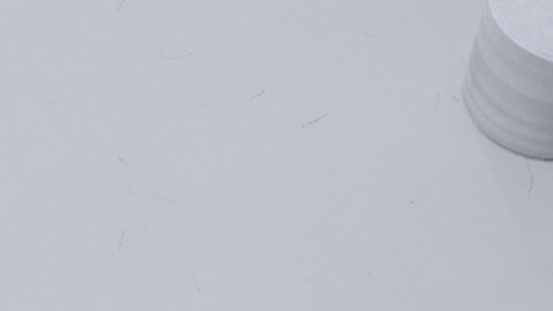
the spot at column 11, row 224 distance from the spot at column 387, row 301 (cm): 8
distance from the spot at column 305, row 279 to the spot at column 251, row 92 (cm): 5
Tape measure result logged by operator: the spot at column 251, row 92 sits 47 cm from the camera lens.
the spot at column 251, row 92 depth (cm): 47
